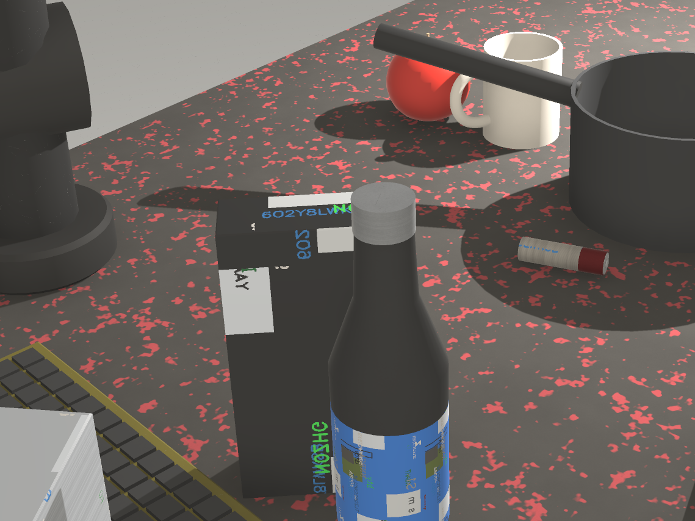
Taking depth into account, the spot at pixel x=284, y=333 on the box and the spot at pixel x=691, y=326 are 33 centimeters apart.
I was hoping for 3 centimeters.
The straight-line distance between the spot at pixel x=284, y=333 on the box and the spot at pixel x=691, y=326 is 33 centimeters.
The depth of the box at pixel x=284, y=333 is 73 centimeters.
